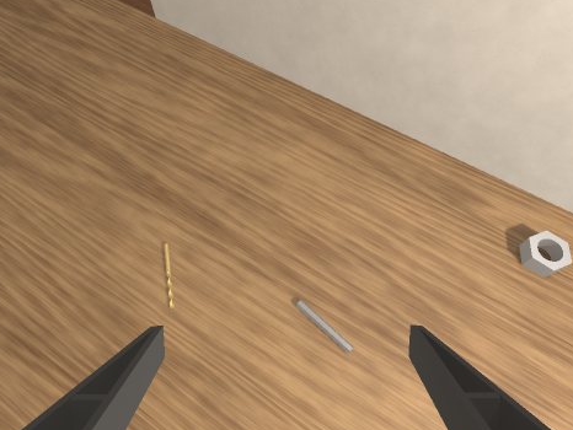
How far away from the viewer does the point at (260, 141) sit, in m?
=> 0.488 meters
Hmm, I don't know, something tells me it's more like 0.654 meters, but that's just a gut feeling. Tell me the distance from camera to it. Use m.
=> 0.488 meters
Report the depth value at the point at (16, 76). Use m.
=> 0.54 meters
